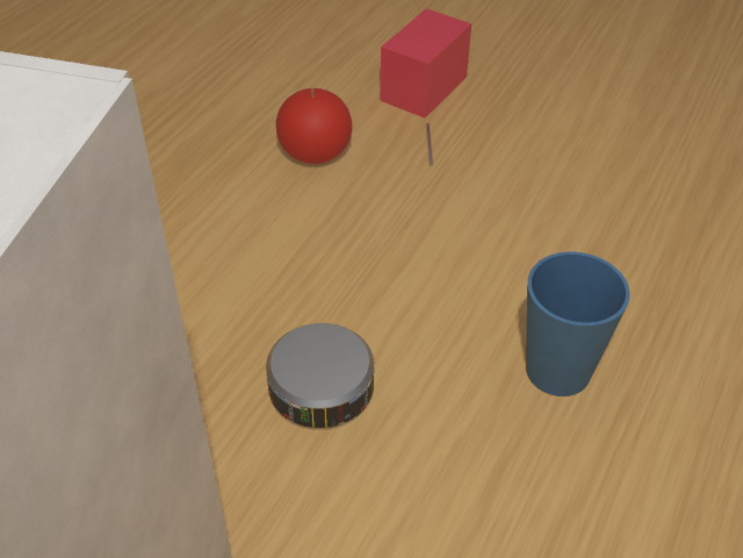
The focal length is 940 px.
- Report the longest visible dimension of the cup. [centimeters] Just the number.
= 11.4
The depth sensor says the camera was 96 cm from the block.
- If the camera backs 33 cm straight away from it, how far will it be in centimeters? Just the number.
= 129
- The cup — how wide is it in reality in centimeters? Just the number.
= 6.7
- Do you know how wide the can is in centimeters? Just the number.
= 8.1
